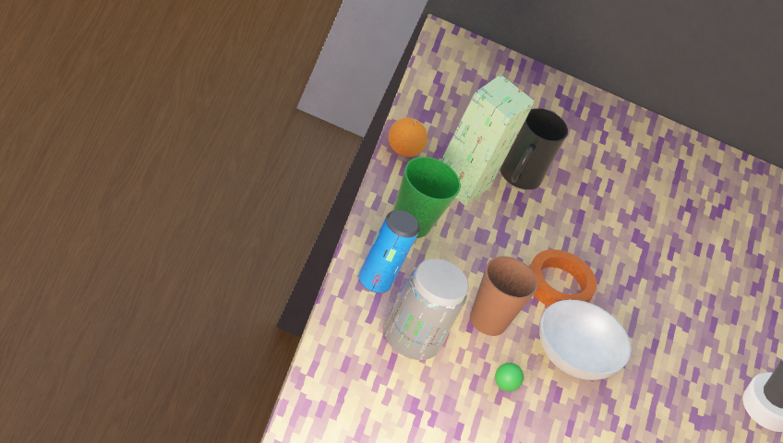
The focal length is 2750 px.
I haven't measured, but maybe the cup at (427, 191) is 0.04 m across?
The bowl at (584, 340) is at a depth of 4.18 m.
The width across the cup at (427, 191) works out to 0.08 m.
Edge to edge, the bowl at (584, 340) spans 0.14 m.
